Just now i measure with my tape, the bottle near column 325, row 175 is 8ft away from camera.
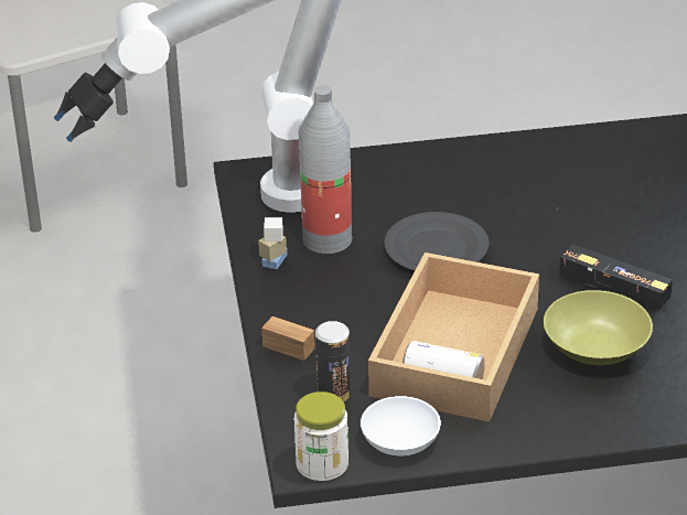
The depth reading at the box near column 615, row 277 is 8ft.
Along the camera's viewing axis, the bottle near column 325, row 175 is 8ft out.
